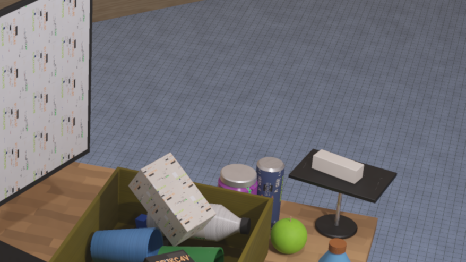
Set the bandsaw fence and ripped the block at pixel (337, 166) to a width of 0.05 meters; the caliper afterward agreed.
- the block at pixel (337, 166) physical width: 0.05 meters.
